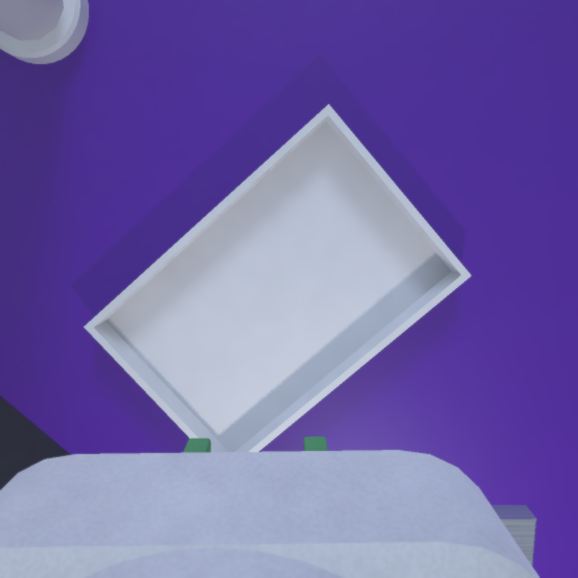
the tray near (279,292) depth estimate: 45.8 cm
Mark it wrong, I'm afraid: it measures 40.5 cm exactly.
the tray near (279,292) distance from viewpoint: 40.5 cm
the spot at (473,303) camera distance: 40.7 cm
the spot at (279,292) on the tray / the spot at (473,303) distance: 15.9 cm
